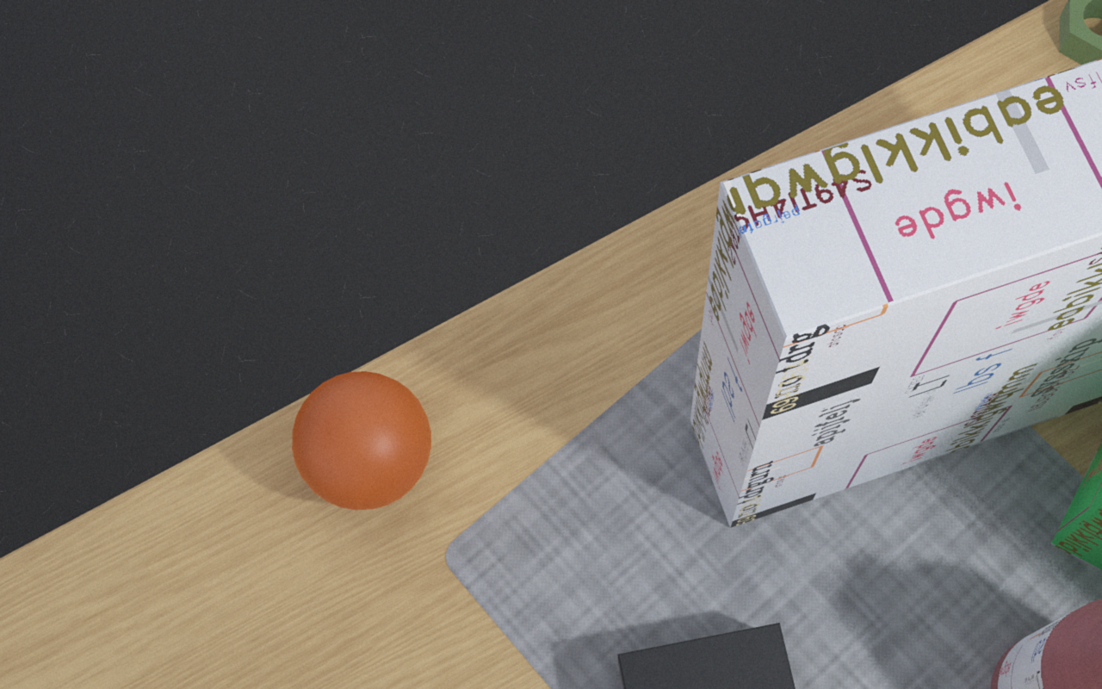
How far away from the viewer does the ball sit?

Estimated at 65.4 centimeters.

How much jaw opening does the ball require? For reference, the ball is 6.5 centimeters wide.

6.5 centimeters

